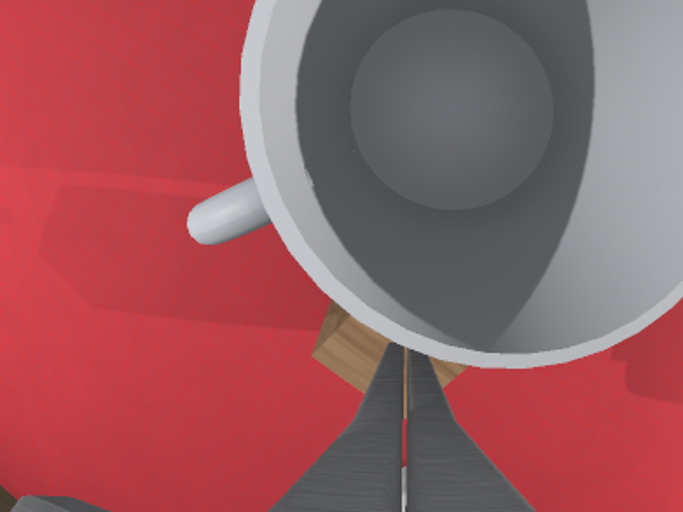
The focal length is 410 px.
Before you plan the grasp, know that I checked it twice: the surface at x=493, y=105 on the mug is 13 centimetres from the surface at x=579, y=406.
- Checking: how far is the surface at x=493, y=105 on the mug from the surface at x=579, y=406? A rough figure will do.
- 13 centimetres.
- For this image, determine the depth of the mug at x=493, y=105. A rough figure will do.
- 11 centimetres.
